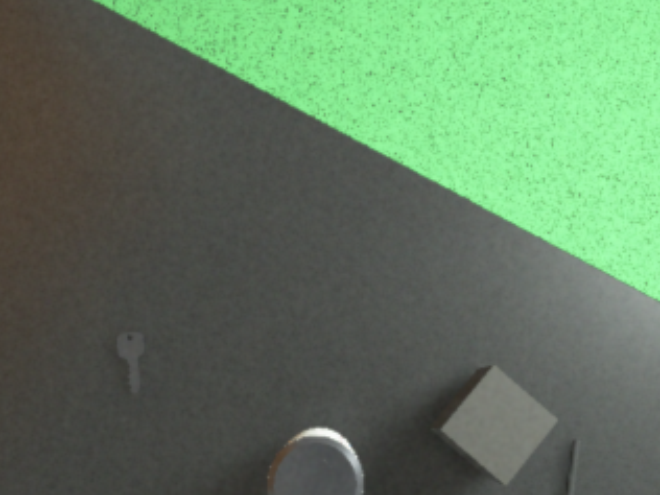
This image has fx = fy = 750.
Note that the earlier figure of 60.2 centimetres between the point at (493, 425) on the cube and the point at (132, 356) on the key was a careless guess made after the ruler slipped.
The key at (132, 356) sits 54.8 centimetres from the camera.
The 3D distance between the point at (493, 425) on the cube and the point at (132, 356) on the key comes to 26 centimetres.
